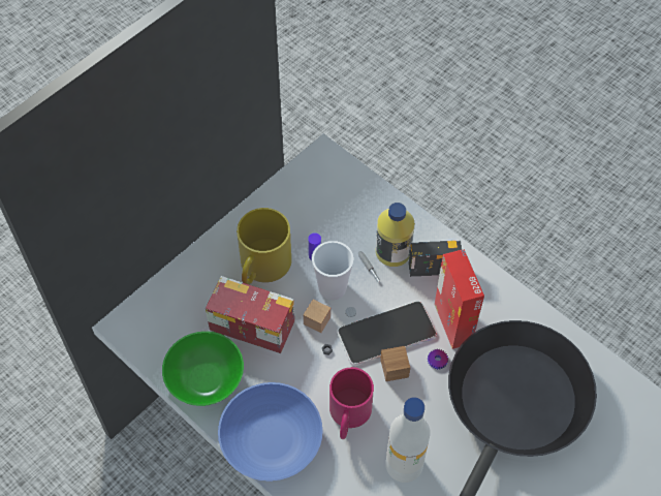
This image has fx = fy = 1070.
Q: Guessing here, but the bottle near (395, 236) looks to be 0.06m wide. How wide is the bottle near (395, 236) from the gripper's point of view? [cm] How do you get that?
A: Distance from the camera ≈ 183.6 cm
Opposite edges: (377, 233), (412, 236)
Size in the image = √((412 - 377)² + (236 - 233)²) = 35 px
Physical size = distance from the camera × size in the image / focal length = 183.6 × 35 / 1070 = 6.0 cm
